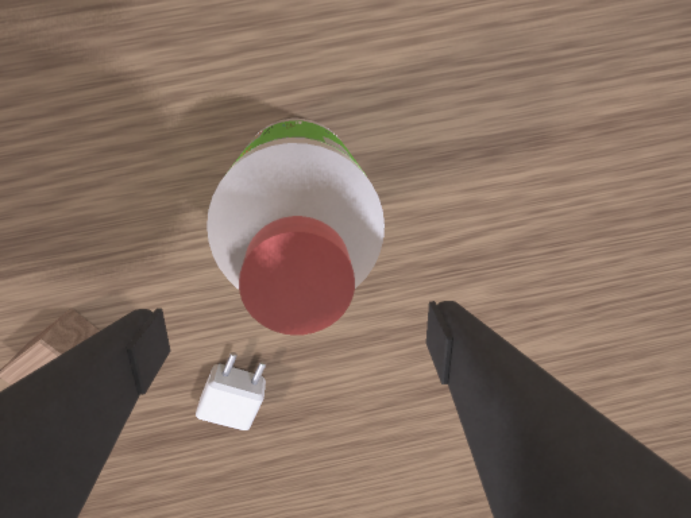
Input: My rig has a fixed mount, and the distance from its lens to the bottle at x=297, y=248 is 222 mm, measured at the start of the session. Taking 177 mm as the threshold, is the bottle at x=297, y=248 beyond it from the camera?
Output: Yes
